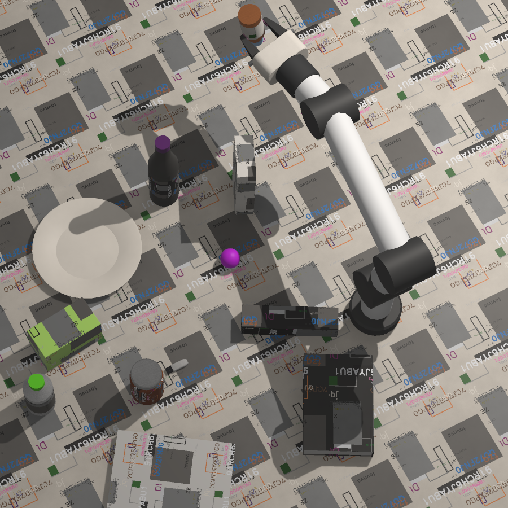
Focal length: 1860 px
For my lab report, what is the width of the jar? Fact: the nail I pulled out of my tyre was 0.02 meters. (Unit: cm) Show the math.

Distance ≈ 351.3 cm
Edge pixels: (130, 381), (163, 381)
Size in the image = 163 − 130 = 33 px
Actual size = distance × size in the image / focal length = 351.3 × 33 / 1860 = 6.2 cm
